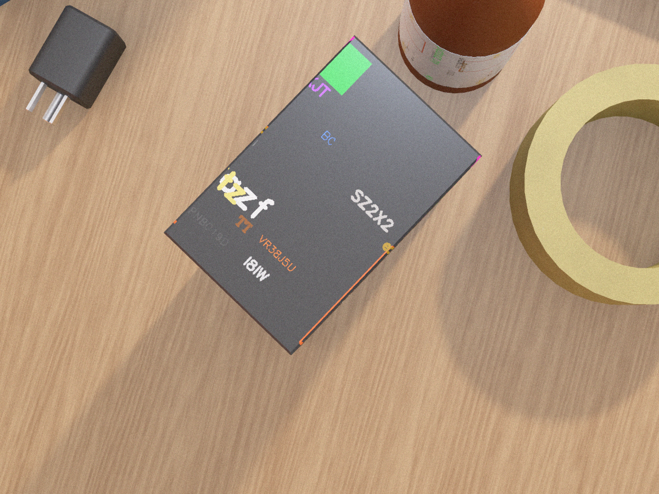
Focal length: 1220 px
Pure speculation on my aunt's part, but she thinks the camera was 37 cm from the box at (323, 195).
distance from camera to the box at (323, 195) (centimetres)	43
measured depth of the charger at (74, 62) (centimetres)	56
